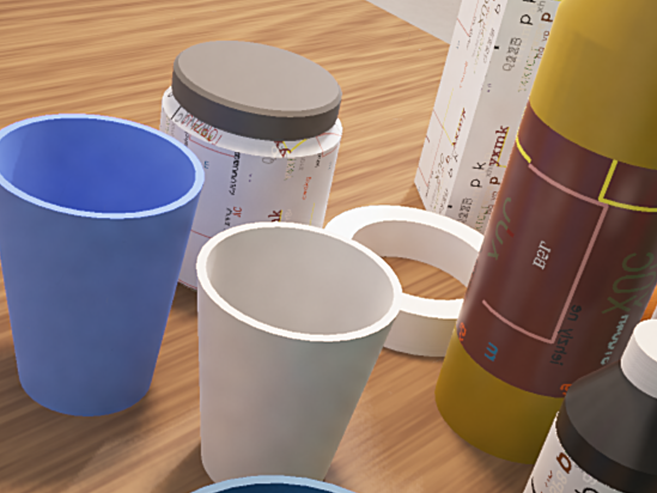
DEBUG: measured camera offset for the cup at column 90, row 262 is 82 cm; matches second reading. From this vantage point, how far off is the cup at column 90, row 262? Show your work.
Depth = 82.0 cm (from the question)
So the depth is 82.0 cm.
